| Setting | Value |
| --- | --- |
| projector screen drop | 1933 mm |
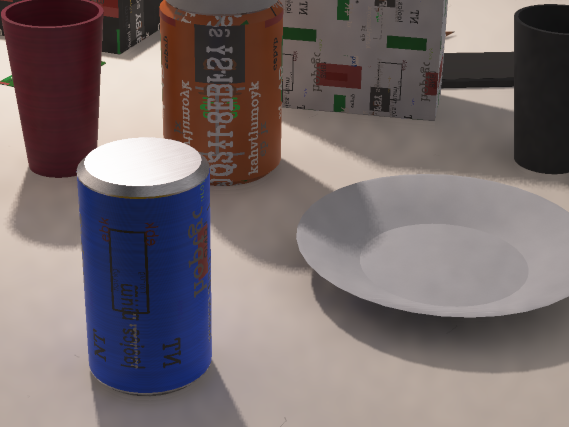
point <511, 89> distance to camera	1051 mm
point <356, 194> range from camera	822 mm
